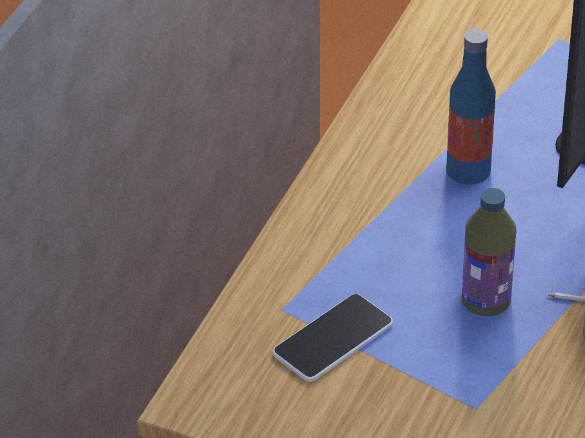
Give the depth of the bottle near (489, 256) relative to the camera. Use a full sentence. The distance from the camera to the bottle near (489, 256) is 3.08 metres.
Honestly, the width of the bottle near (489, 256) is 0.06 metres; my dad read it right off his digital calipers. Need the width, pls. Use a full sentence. The span of the bottle near (489, 256) from edge to edge is 0.06 metres.
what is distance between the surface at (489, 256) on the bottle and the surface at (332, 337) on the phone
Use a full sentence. A straight line from the surface at (489, 256) on the bottle to the surface at (332, 337) on the phone would be 0.21 metres long.
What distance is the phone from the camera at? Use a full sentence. Seen from the camera, the phone lies at a depth of 2.99 metres.
